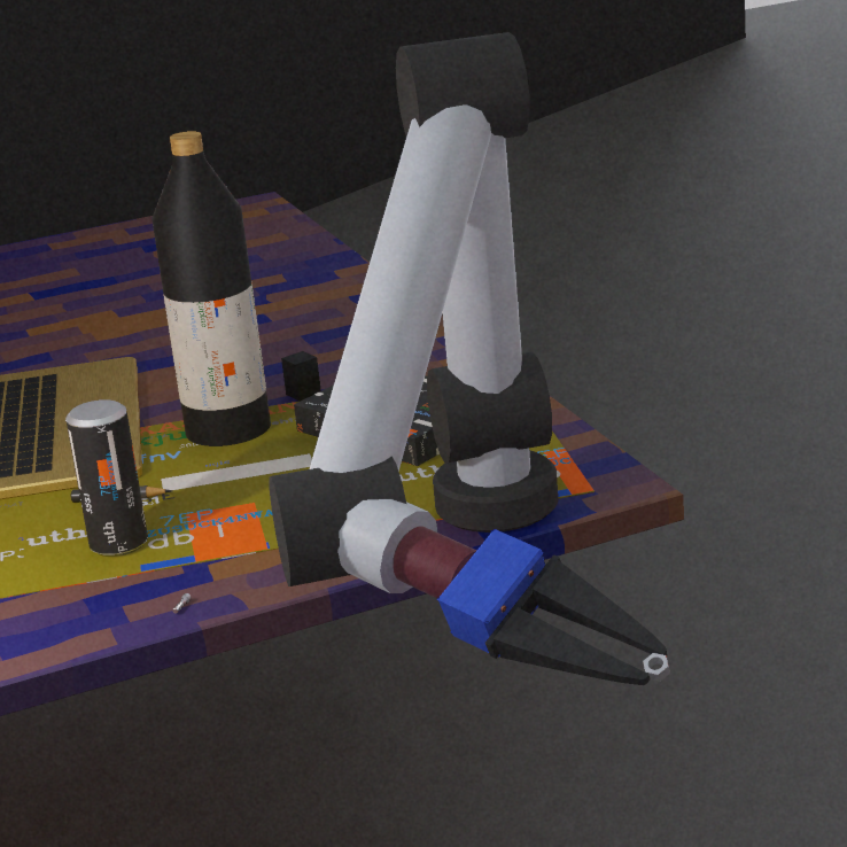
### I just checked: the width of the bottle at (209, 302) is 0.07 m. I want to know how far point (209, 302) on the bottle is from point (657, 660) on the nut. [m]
0.59

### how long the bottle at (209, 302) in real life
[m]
0.26

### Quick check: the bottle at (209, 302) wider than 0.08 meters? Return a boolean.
false

